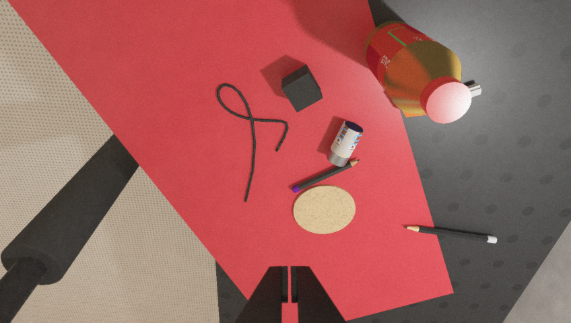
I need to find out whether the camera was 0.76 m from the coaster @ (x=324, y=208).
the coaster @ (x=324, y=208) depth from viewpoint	0.472 m
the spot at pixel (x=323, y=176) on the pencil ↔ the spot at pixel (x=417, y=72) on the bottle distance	0.212 m
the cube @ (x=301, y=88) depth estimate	0.351 m
